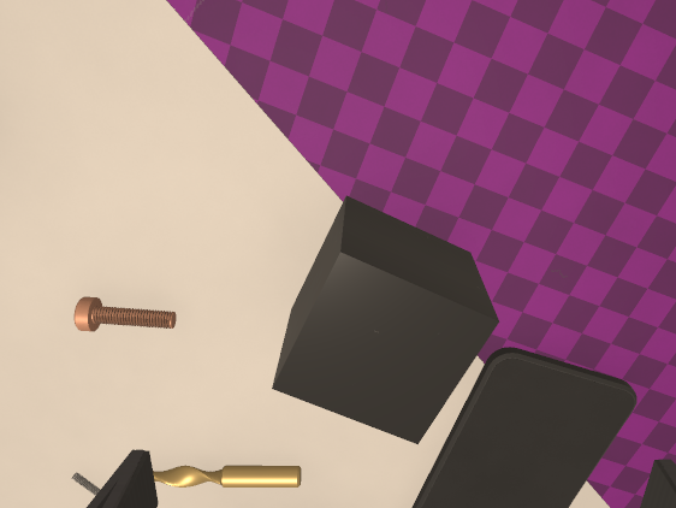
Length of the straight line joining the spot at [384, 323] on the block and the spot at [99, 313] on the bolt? Measured in 3D, the distance from the spot at [384, 323] on the block to the spot at [99, 313] on the bolt is 136 mm.
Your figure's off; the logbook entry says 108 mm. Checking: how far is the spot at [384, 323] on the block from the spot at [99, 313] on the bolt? The spot at [384, 323] on the block and the spot at [99, 313] on the bolt are 108 mm apart.
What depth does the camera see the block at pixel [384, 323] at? The z-distance from the camera to the block at pixel [384, 323] is 156 mm.
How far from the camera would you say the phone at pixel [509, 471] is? The z-distance from the camera to the phone at pixel [509, 471] is 228 mm.
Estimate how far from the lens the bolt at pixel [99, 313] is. Measured from the camera, the bolt at pixel [99, 313] is 205 mm away.
